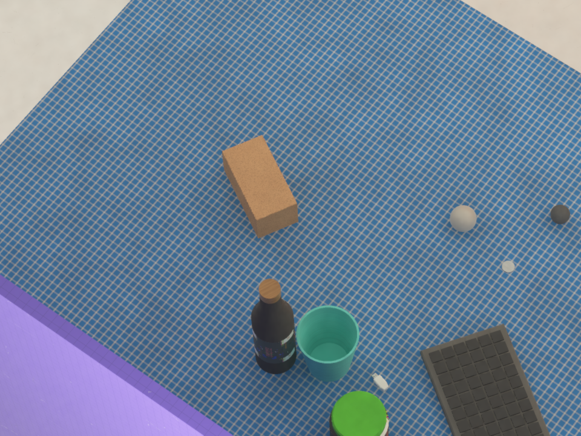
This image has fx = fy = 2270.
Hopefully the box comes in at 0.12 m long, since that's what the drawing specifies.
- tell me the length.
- 0.14 m
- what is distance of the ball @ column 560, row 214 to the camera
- 3.37 m
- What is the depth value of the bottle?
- 3.16 m
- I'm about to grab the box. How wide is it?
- 0.07 m
